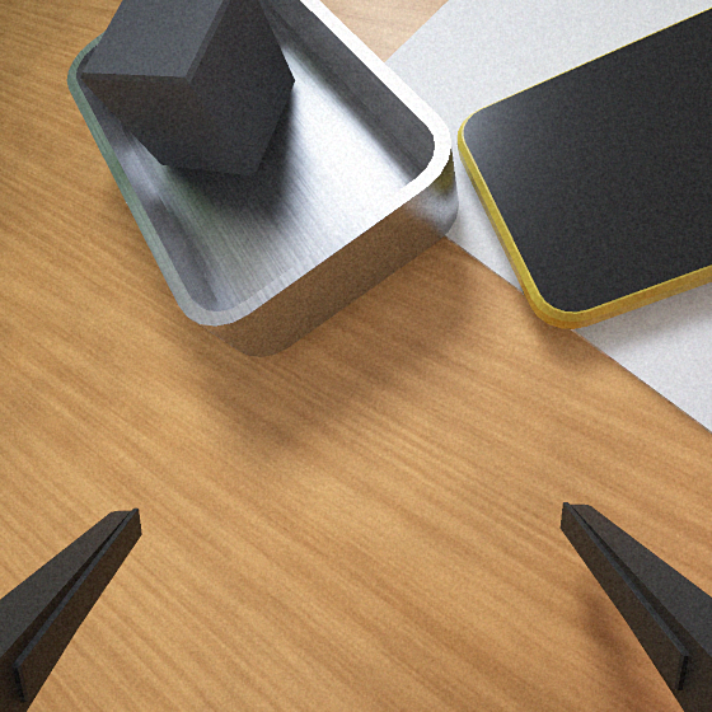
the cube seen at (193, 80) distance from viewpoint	135 millimeters
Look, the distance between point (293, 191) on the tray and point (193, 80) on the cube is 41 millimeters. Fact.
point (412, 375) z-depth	132 millimeters
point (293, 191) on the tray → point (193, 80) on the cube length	41 millimeters
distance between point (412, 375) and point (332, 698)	79 millimeters
